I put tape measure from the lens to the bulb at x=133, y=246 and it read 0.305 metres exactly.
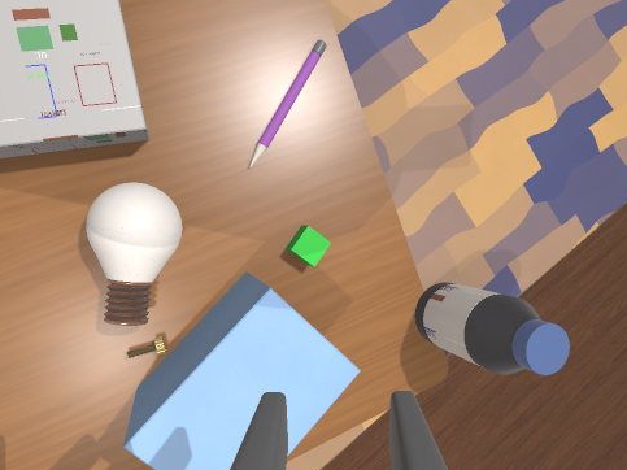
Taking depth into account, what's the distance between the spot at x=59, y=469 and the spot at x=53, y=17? I get 0.272 metres.
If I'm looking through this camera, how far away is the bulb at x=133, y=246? That's 0.305 metres.
